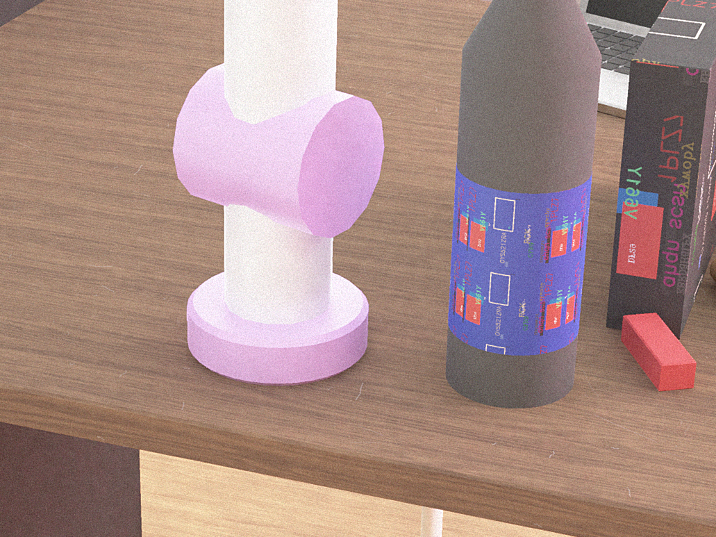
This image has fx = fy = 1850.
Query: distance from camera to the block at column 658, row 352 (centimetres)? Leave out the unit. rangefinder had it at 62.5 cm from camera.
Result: 62.5
